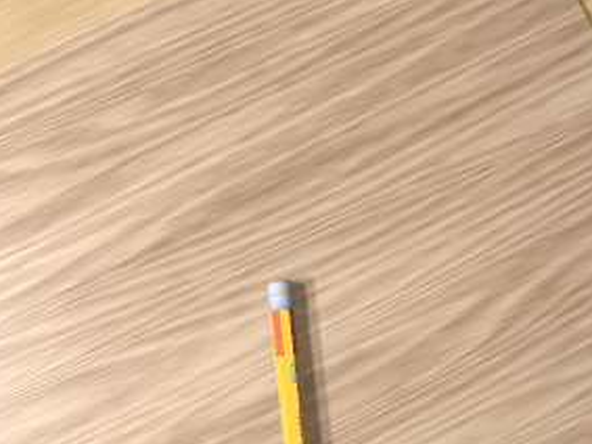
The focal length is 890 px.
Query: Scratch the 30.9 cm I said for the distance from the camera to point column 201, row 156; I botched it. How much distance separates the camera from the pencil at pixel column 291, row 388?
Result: 26.5 cm
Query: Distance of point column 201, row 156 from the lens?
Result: 28.8 cm
